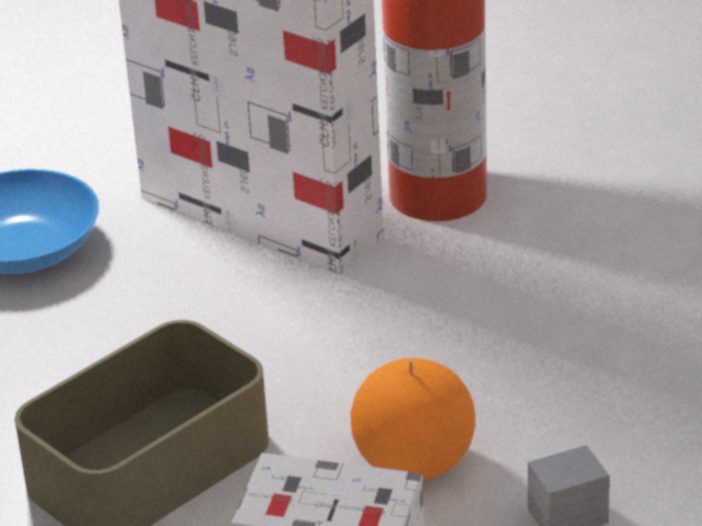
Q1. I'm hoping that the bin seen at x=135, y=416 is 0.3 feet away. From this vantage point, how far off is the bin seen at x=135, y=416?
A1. 5.1 feet

